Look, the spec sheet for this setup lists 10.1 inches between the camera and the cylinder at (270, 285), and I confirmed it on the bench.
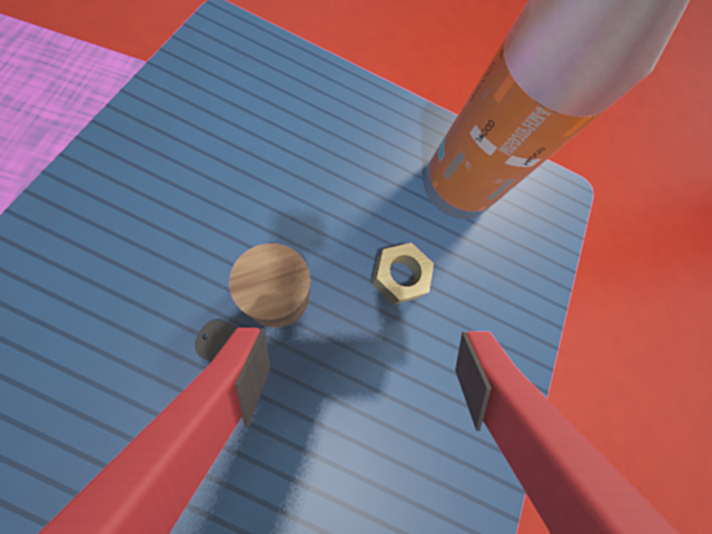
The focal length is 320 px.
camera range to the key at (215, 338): 11.5 inches.
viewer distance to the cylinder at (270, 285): 10.1 inches.
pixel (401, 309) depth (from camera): 13 inches.
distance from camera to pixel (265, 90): 15.1 inches.
